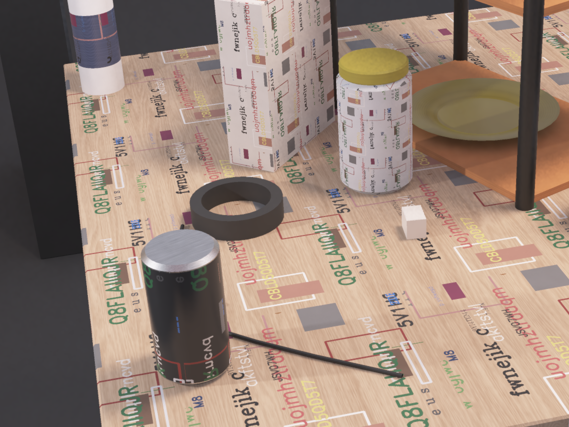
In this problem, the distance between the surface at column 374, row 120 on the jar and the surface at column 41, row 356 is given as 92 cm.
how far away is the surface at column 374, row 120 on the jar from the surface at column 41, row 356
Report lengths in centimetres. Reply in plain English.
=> Straight line: 92 cm.
